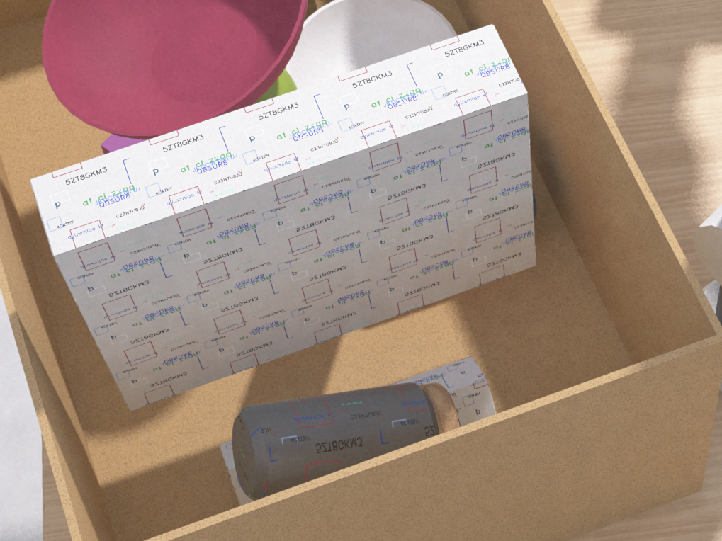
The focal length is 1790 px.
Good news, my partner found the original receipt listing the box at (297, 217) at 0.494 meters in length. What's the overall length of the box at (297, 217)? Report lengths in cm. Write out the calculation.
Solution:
Real span = 49.4 cm, as given
No estimate is needed, so the answer is 49.4 cm.
